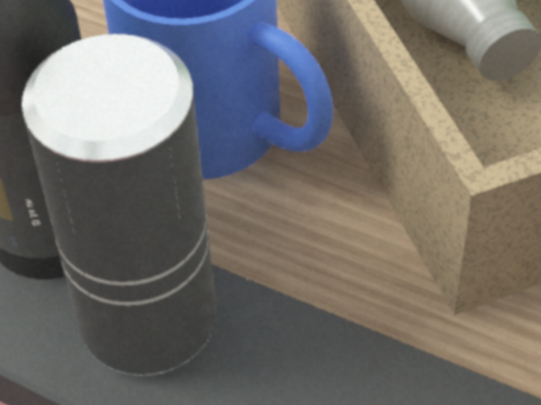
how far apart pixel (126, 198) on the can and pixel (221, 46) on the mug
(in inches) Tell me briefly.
4 inches
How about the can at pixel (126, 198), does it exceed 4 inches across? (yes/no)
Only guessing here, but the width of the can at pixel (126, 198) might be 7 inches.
no
